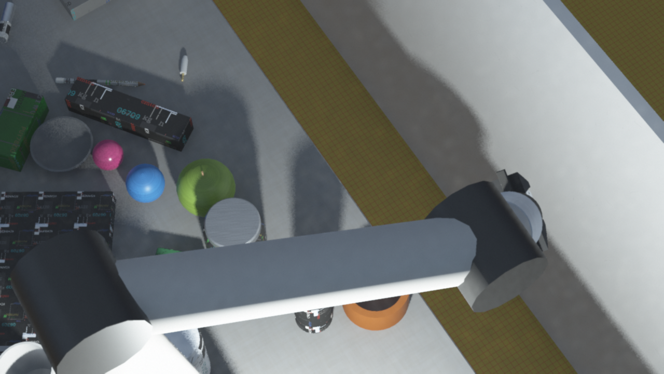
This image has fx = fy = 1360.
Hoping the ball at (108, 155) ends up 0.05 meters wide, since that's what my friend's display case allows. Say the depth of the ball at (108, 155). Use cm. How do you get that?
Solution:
Actual size ≈ 4.4 cm
Opposite edges: (92, 155), (123, 155)
Size in pixels = 123 - 92 = 31 px
Distance = focal length × actual size / size in pixels = 1360 × 4.4 / 31 = 193.0 cm
